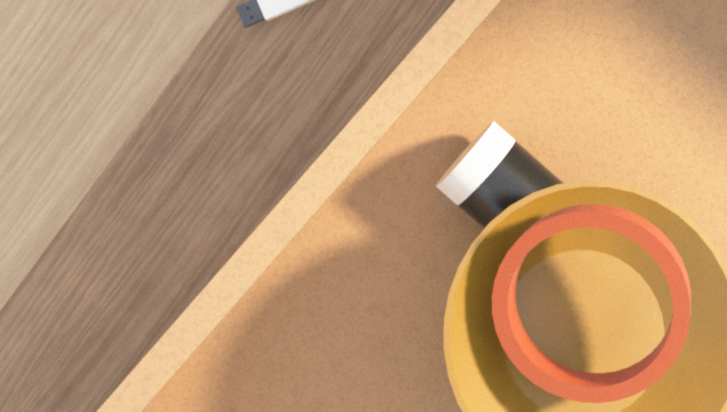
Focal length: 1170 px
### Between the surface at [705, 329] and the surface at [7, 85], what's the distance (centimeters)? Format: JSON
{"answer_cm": 117.7}

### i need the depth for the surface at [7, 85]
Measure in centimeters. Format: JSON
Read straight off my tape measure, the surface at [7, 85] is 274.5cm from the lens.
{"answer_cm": 274.5}

